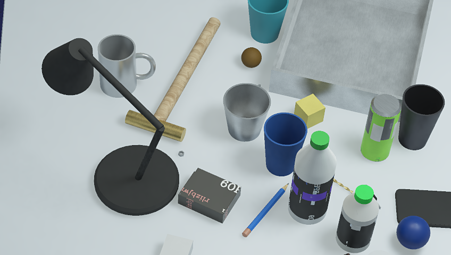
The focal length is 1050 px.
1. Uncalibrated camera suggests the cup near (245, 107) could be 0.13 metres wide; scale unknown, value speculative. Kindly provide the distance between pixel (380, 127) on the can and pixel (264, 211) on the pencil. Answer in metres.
0.25 metres
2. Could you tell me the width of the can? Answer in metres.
0.05 metres
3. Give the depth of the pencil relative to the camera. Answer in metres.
1.82 metres
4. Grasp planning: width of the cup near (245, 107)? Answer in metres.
0.08 metres
